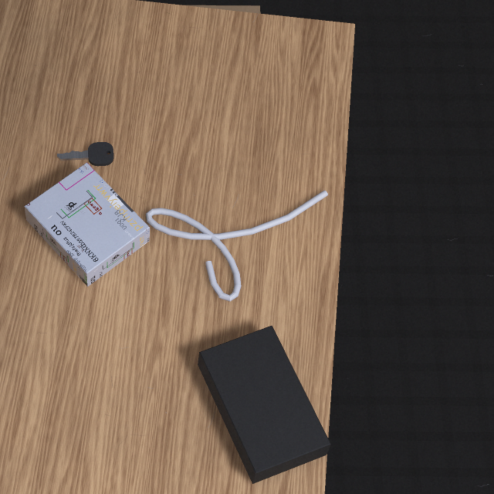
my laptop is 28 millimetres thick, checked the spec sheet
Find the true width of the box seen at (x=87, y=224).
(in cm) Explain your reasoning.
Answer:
Depth ≈ 111.6 cm
Endpoints: (53, 186), (121, 260)
Size in pixels = √((121 − 53)² + (260 − 186)²) = 100 px
Focal length ≈ 1290 px
Actual size = depth × size in pixels / focal length = 111.6 × 100 / 1290 = 8.7 cm
